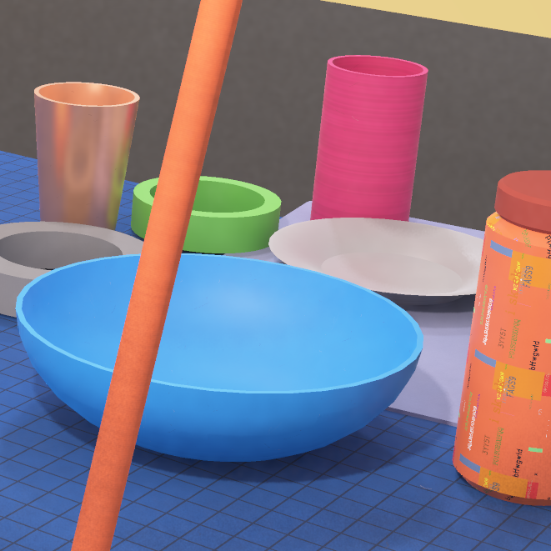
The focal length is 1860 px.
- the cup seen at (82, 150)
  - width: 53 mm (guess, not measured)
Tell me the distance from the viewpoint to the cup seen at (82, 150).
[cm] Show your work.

True size ≈ 5.7 cm
Endpoints: (37, 148), (127, 159)
Size in pixels = √((127 - 37)² + (159 - 148)²) = 91 px
Distance from the camera = focal length × true size / size in pixels = 1860 × 5.7 / 91 = 116.5 cm
